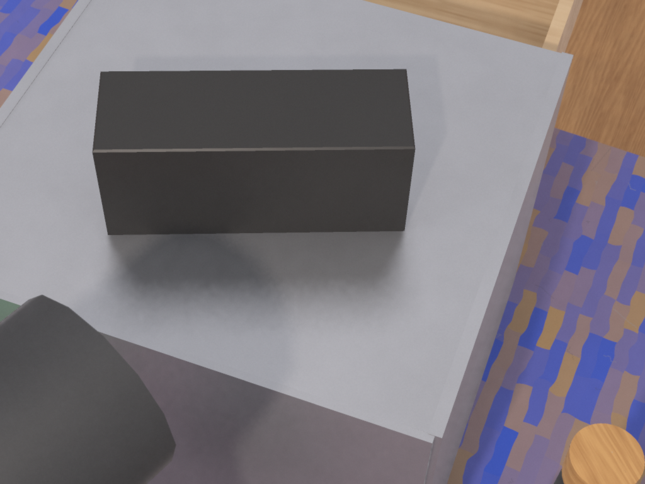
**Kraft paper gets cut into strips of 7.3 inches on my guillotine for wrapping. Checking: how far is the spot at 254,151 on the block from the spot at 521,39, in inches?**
13.1

